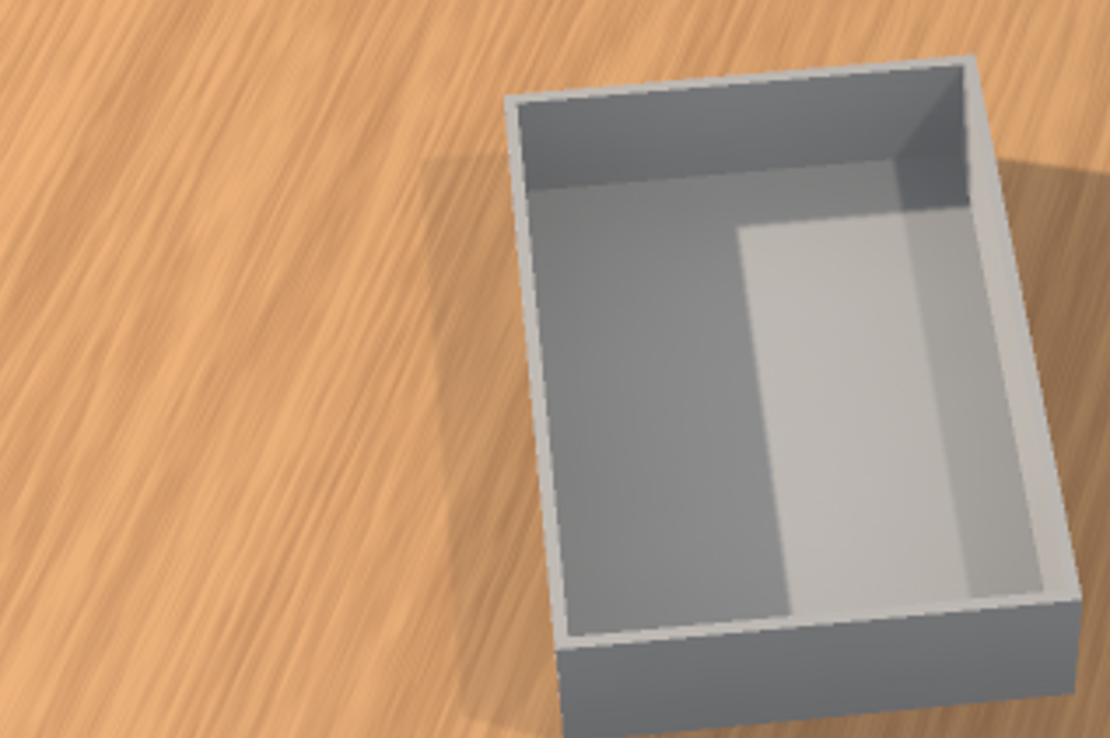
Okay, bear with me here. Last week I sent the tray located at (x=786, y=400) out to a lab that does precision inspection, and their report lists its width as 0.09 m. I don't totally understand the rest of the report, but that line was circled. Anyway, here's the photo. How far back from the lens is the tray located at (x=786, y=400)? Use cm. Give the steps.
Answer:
Physical size ≈ 9.0 cm, as given
Edge pixels: (533, 419), (1035, 372)
Apparent size = √((1035 − 533)² + (419 − 372)²) = 504 px
Focal length ≈ 4080 px
Distance = focal length × physical size ÷ apparent size = 4080 × 9.0 ÷ 504 = 72.9 cm
